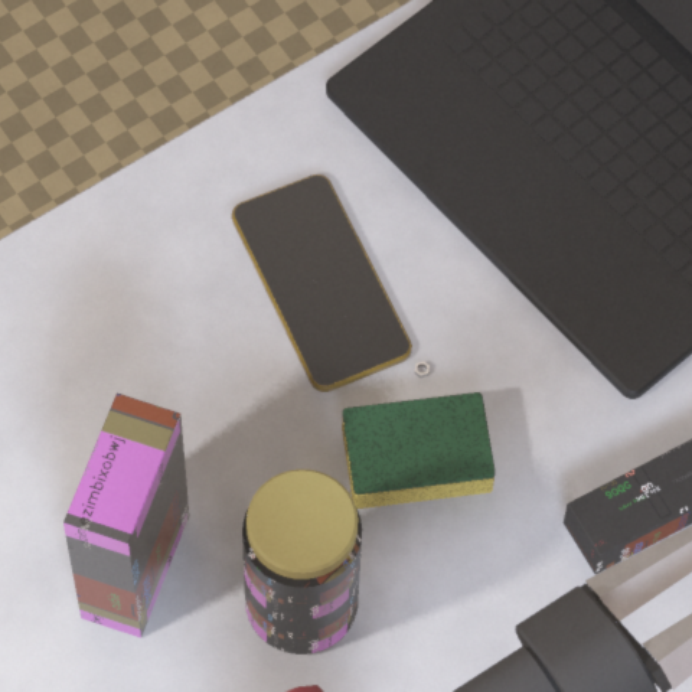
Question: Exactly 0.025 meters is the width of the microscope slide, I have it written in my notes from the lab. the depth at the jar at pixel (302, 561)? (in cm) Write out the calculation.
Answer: Actual span ≈ 7.1 cm
Edge pixels: (244, 561), (359, 561)
Span in the image = 359 − 244 = 115 px
Focal length ≈ 3060 px
Depth = focal length × actual span / span in the image = 3060 × 7.1 / 115 = 188.9 cm
